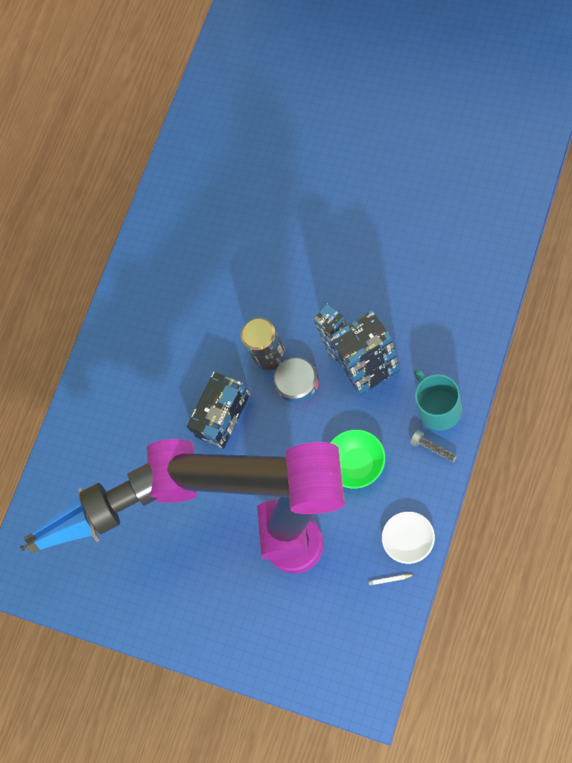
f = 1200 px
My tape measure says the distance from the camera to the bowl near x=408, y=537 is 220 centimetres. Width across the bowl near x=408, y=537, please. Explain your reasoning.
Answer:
Distance from the camera ≈ 220.0 cm, as given
Endpoints: (382, 537), (433, 537)
Apparent size = 433 - 382 = 51 px
Physical size = distance from the camera × apparent size / focal length = 220.0 × 51 / 1200 = 9.3 cm
